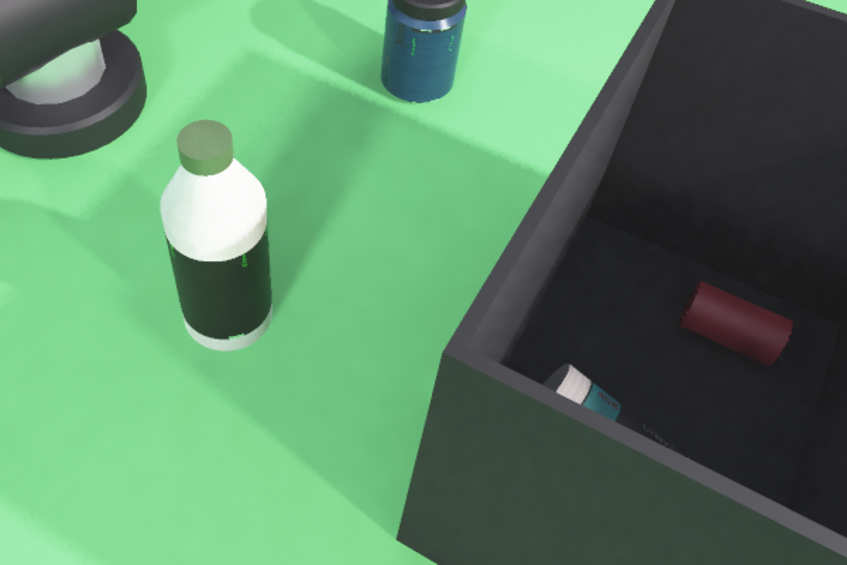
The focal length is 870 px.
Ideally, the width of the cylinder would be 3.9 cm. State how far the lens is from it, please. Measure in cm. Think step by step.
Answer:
Physical size ≈ 3.2 cm
Edge pixels: (726, 346), (746, 301)
Size in pixels = √((746 - 726)² + (346 - 301)²) = 49 px
Depth = focal length × physical size / size in pixels = 870 × 3.2 / 49 = 56.8 cm
